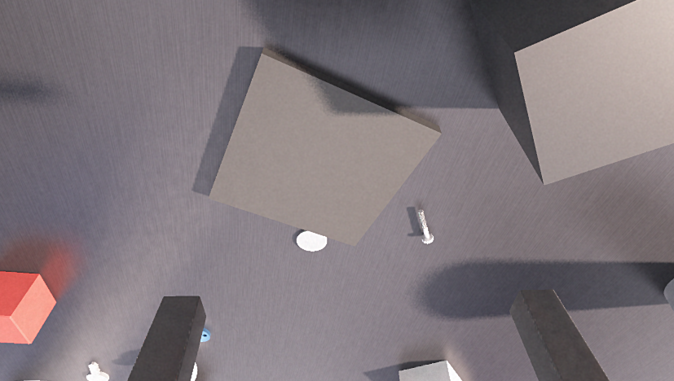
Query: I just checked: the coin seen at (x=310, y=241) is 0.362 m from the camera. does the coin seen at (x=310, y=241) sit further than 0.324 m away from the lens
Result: yes
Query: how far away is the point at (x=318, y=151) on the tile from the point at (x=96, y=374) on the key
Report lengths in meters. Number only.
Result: 0.471
